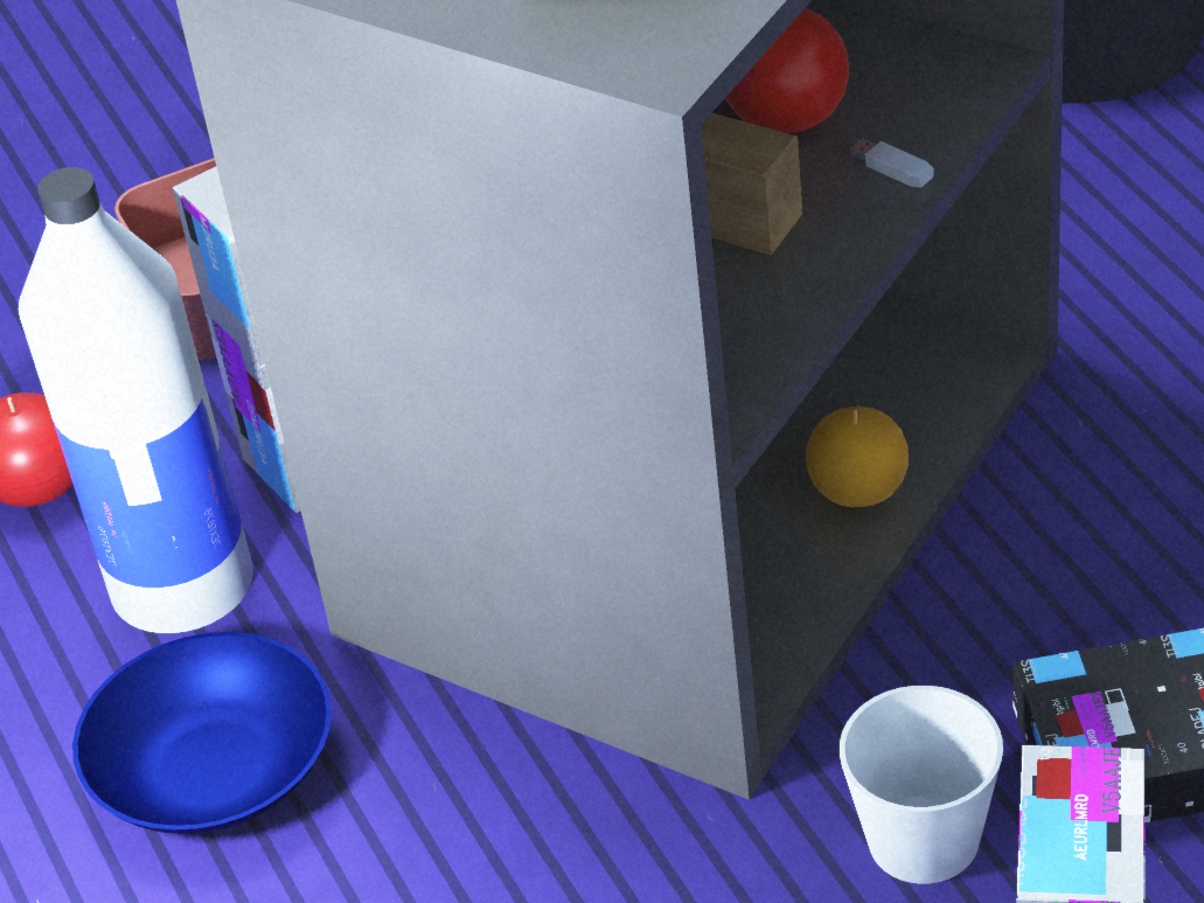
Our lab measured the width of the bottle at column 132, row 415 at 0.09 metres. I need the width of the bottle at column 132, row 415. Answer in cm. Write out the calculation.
Actual span ~ 9.0 cm (given)
Answer: 9.0 cm
